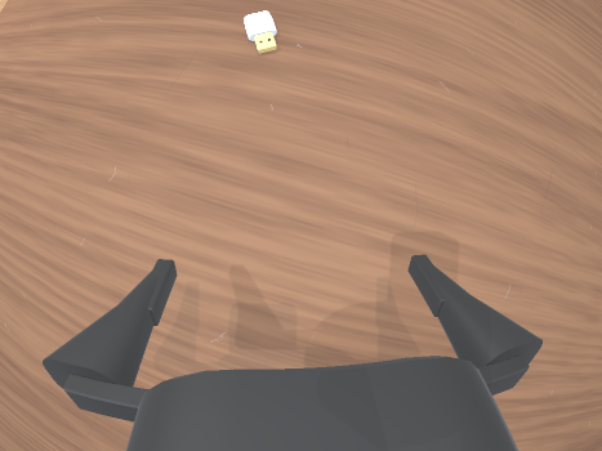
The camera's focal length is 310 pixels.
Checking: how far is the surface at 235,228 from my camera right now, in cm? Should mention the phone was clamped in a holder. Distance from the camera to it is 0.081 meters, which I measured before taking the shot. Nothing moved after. 8.1 cm
